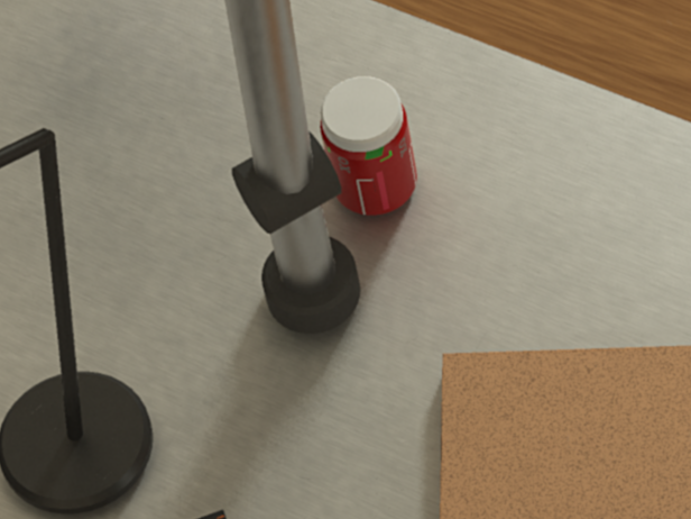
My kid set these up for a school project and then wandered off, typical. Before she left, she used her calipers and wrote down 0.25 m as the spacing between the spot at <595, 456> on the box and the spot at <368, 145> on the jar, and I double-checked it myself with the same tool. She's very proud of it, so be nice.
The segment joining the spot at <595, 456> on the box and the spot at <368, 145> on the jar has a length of 0.25 m.
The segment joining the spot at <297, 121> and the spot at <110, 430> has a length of 0.27 m.
